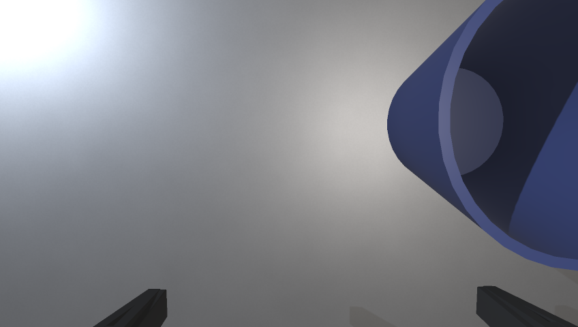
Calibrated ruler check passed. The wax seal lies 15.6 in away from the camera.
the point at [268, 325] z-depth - 7.3 in
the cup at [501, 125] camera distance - 7 in
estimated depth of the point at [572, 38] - 5 in
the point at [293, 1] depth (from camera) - 6.8 in
